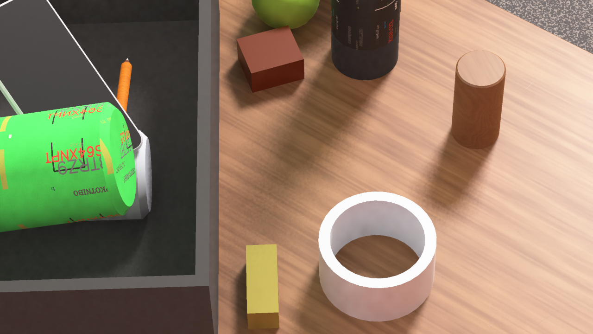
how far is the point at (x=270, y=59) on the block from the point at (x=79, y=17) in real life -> 0.19 m
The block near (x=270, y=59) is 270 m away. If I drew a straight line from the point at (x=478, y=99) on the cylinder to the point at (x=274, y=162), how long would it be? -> 0.18 m
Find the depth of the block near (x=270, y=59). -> 270 m can't be right. It looks like about 1.58 m.
